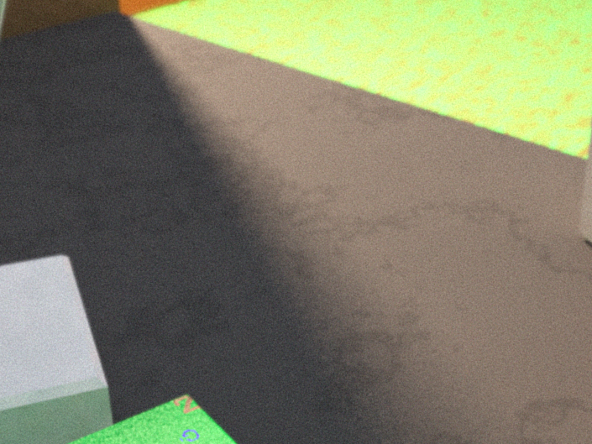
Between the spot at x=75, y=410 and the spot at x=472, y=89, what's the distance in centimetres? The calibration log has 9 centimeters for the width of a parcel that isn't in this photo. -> 205
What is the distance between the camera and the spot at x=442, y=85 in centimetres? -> 225
